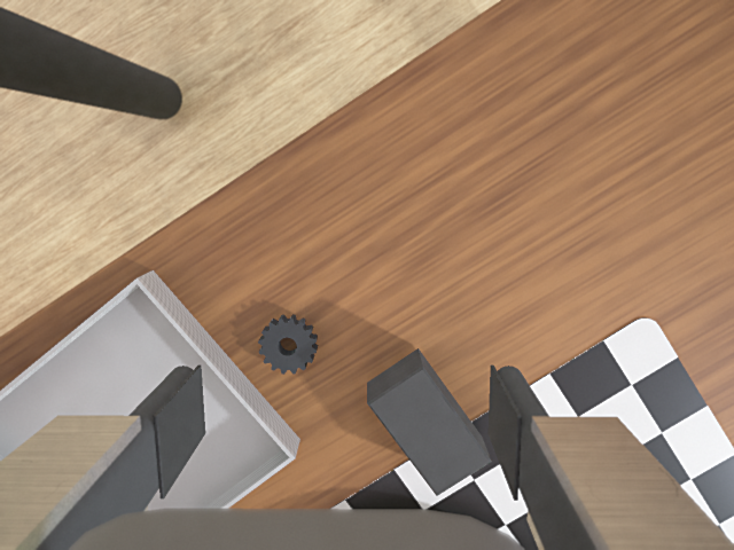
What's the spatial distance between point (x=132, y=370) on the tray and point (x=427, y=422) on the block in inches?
approx 7.9 in
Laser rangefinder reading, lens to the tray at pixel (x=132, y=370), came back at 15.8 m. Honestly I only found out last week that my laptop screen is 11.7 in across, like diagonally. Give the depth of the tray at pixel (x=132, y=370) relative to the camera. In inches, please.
Roughly 15.8 in. The 15.8 m figure must have the wrong number or unit.
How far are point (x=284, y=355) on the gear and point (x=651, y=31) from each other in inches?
approx 12 in
